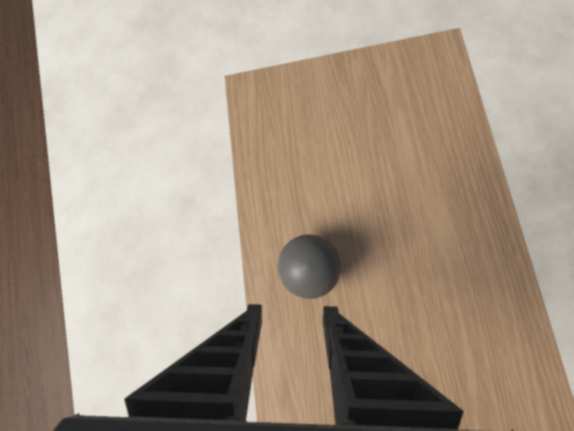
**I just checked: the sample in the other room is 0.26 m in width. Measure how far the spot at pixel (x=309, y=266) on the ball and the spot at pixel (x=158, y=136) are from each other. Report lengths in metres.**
0.24 m

